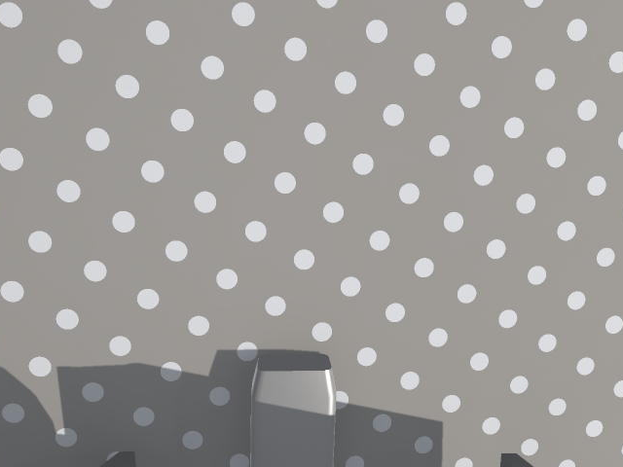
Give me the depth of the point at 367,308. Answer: Around 10.9 centimetres
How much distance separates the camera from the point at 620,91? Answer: Around 10.6 centimetres
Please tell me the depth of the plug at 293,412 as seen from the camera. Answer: Around 10.1 centimetres
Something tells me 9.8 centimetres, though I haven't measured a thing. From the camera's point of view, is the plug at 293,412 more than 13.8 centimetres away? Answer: No
